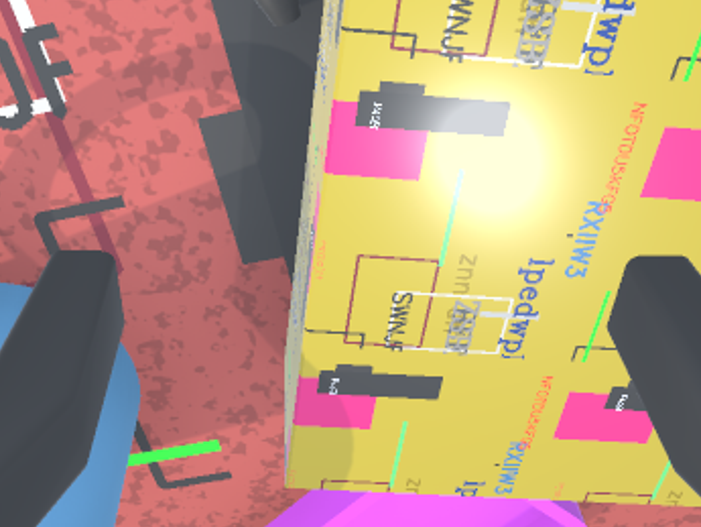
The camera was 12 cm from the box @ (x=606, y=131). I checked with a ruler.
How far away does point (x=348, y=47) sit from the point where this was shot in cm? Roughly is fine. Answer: 11 cm
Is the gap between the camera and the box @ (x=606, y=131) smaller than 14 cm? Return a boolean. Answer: true
